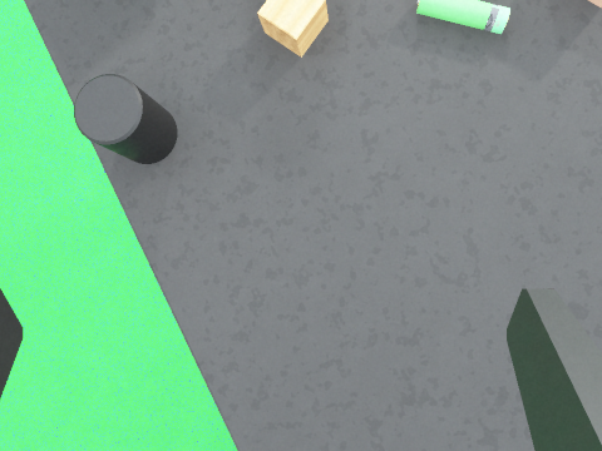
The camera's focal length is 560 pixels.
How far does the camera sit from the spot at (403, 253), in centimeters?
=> 32
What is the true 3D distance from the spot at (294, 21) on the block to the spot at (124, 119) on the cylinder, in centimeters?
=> 10.7
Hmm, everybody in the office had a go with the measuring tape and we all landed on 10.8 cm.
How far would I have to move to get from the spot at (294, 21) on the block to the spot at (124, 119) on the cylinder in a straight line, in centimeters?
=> 10.8
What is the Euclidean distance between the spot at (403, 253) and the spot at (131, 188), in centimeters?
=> 17
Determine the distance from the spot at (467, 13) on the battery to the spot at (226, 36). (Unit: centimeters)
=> 14.3
